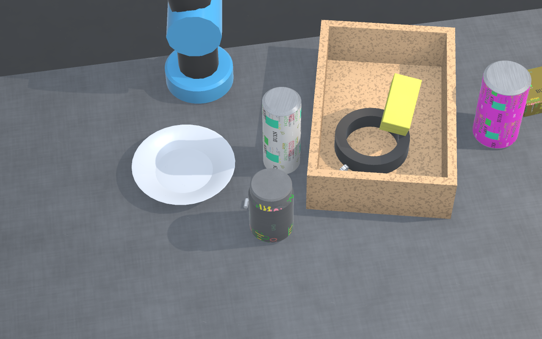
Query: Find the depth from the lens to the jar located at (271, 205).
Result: 4.8 feet
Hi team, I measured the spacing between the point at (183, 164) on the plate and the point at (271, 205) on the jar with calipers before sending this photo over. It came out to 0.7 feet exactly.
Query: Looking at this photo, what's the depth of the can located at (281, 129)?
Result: 5.2 feet
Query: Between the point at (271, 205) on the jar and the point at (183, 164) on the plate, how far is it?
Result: 0.7 feet
